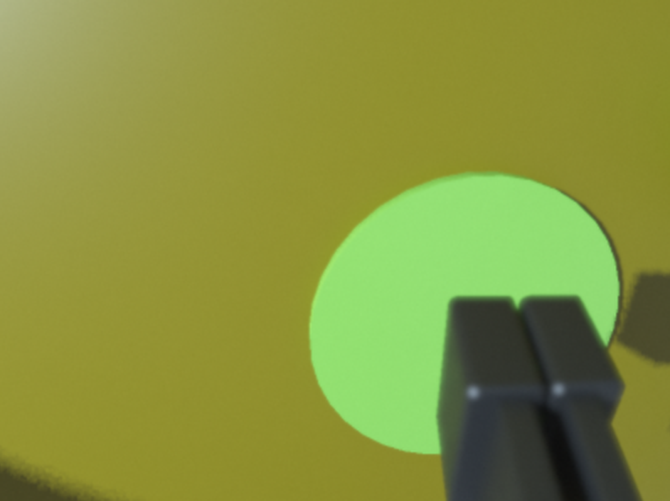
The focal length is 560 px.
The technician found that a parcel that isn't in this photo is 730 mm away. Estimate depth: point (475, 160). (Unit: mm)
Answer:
135 mm
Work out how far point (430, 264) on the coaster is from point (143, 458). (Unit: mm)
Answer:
110 mm
